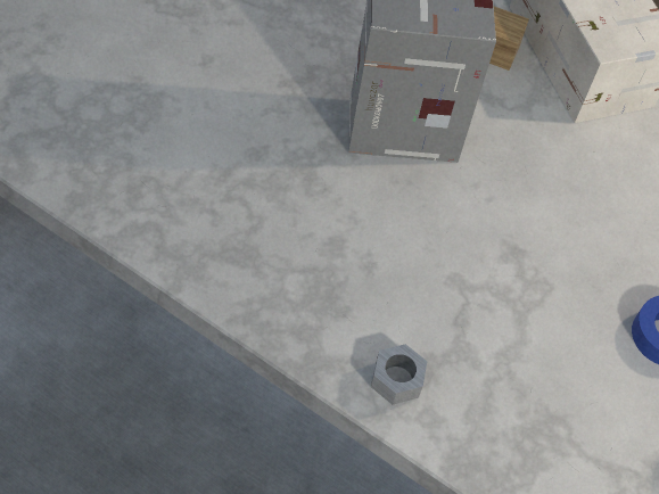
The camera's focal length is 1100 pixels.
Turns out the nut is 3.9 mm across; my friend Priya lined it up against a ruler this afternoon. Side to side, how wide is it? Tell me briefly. That 3.9 mm doesn't fit this picture. I'd estimate 3.9 centimetres.
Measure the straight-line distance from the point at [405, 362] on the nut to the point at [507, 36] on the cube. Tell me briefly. Roughly 35.4 centimetres.
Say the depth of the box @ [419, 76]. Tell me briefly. Its depth is about 89.8 centimetres.
